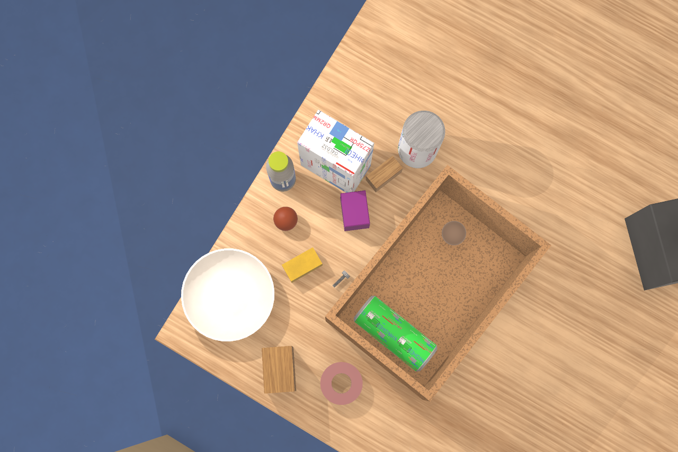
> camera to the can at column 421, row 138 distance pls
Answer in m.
approximately 1.43 metres
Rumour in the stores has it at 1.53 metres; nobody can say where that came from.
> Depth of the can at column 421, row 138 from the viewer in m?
approximately 1.43 metres
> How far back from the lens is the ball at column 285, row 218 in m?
approximately 1.49 metres
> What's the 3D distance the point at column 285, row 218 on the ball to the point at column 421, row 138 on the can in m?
approximately 0.25 metres
